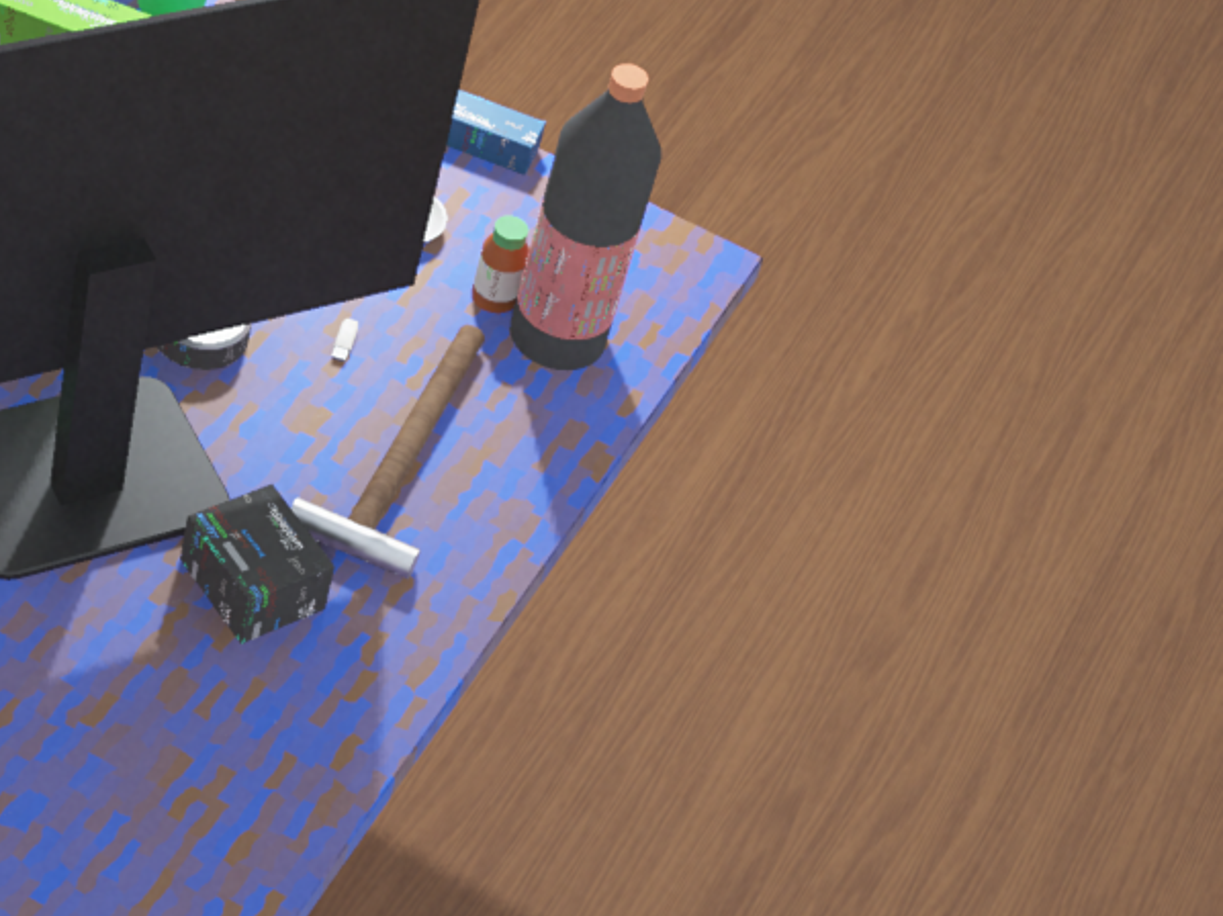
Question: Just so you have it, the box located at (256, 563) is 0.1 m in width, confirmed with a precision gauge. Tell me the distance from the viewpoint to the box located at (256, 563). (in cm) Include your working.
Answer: Actual size ≈ 10.0 cm, as given
Edges: (207, 598), (303, 528)
Size in the image = √((303 - 207)² + (598 - 528)²) = 119 px
Focal length ≈ 3140 px
Depth = focal length · actual size / size in the image = 3140 · 10.0 / 119 = 263.9 cm
